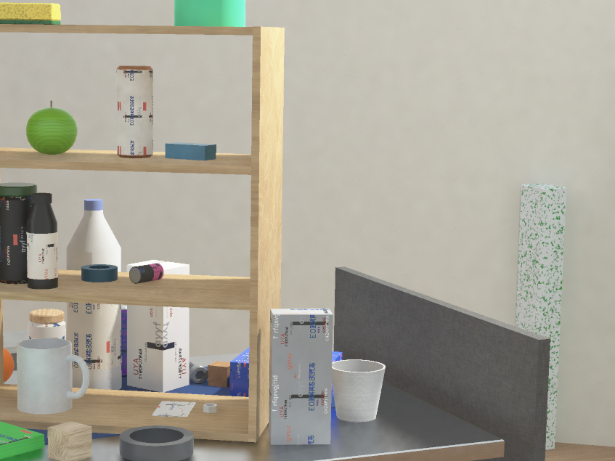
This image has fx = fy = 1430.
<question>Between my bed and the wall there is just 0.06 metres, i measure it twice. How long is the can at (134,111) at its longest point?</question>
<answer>0.13 metres.</answer>
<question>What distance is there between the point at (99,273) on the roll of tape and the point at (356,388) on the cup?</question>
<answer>0.43 metres.</answer>
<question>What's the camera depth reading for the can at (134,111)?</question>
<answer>2.09 metres.</answer>
